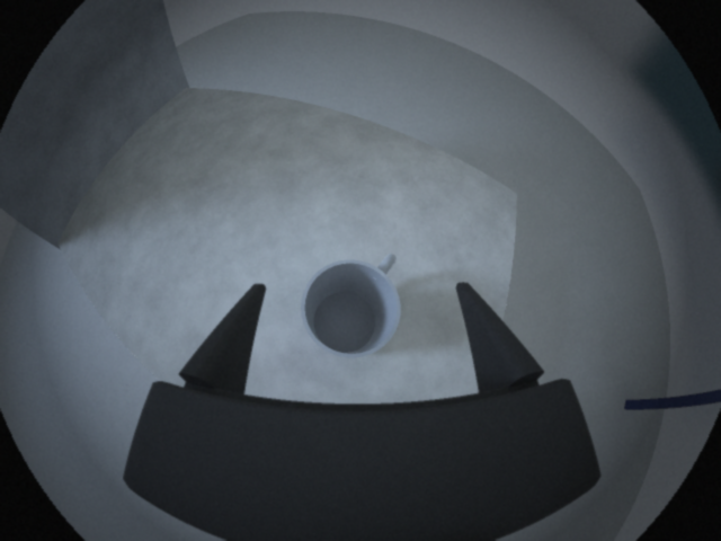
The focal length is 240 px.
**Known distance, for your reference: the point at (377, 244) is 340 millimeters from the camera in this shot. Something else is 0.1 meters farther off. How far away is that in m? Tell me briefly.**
It works out to 0.44 meters.

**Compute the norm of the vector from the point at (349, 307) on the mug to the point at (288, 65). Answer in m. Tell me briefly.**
Straight line: 2.475 meters.

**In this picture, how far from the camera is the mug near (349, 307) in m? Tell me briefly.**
The camera is 0.301 meters from the mug near (349, 307).

